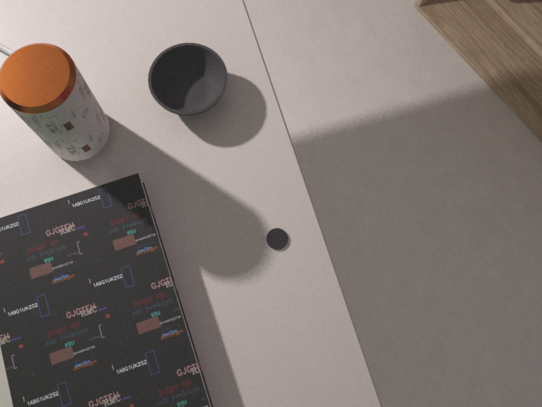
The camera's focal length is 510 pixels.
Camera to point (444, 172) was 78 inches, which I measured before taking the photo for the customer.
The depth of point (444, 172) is 78 inches.
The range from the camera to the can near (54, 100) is 22.5 inches.
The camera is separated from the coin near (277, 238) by 28 inches.
